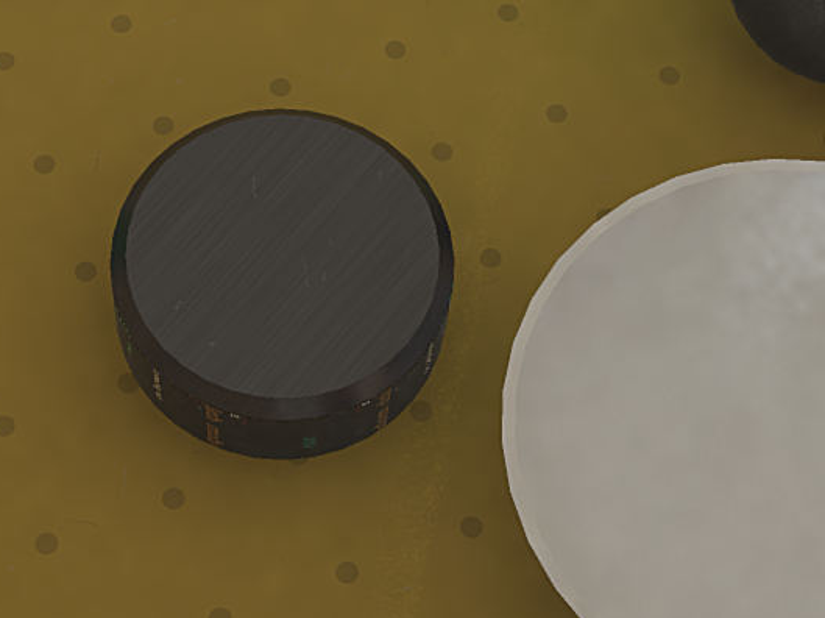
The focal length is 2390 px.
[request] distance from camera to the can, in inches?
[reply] The range from the camera to the can is 22.9 in.
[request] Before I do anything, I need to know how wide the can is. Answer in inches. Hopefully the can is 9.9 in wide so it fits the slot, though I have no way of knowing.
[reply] The physical width of the can comes out to 3.3 in.
